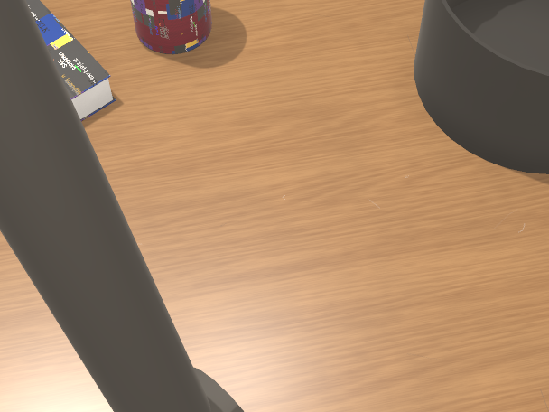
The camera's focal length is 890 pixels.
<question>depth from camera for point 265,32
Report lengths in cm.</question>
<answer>~76.5 centimeters</answer>
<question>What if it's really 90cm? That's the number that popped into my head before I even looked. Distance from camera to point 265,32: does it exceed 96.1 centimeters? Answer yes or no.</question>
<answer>no</answer>
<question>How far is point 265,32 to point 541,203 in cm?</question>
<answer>~27.1 centimeters</answer>
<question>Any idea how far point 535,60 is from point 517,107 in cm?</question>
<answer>~13.4 centimeters</answer>
